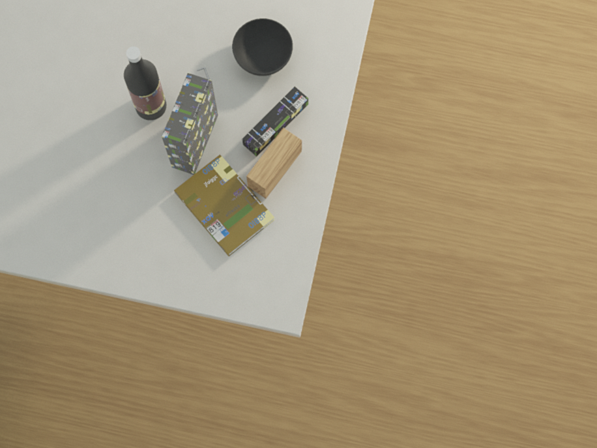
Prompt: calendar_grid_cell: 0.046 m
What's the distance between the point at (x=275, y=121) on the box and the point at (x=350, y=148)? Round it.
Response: 1 m

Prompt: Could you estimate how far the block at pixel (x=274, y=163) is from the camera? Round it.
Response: 2.5 m

